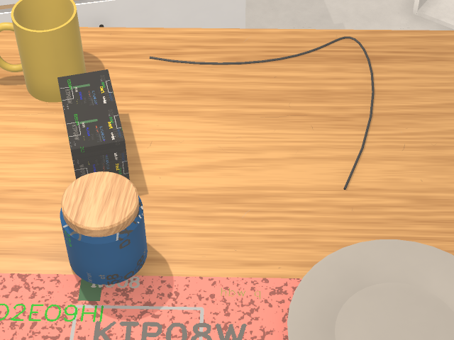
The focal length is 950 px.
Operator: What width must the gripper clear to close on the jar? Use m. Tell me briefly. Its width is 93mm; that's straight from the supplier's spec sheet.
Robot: Using the given value, 0.093 m.
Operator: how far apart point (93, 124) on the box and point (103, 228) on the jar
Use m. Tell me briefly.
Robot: It comes to 0.192 m.
